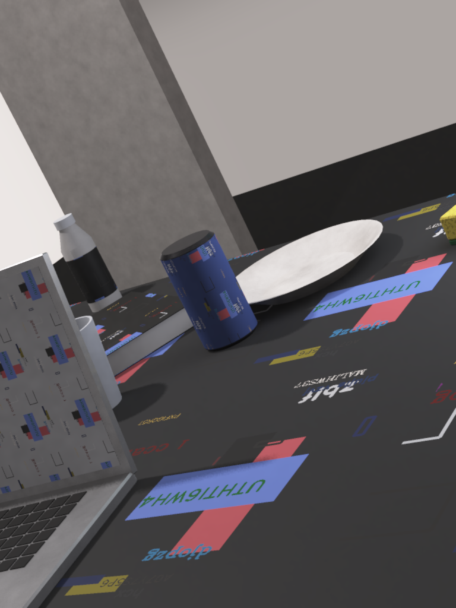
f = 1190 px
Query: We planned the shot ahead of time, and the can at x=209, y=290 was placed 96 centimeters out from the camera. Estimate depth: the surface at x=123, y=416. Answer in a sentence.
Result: The camera sees the surface at x=123, y=416 at a depth of 93.8 centimeters.
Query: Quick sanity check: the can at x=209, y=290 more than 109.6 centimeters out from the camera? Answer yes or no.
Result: no
